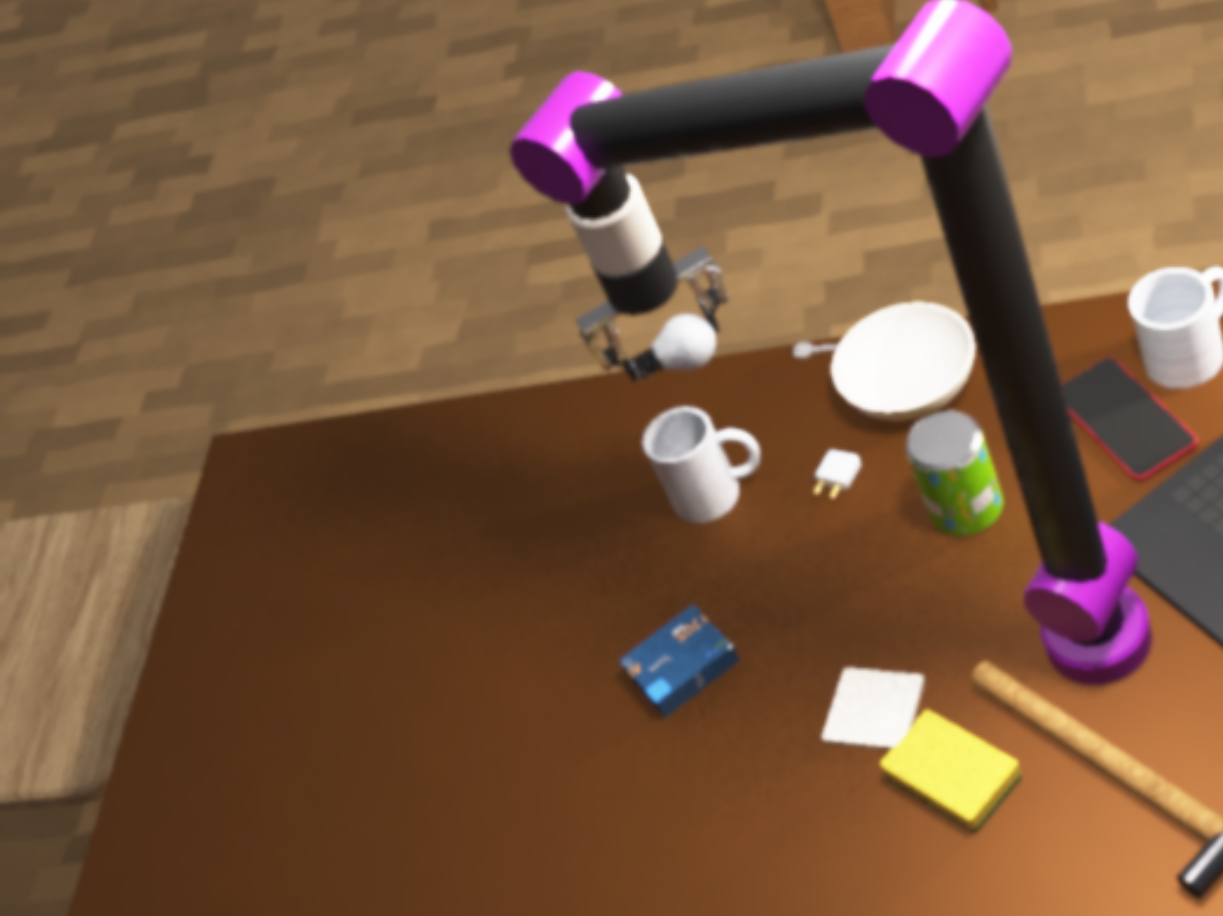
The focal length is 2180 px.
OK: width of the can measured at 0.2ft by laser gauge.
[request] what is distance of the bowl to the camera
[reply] Roughly 6.7ft
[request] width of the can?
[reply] 0.2ft
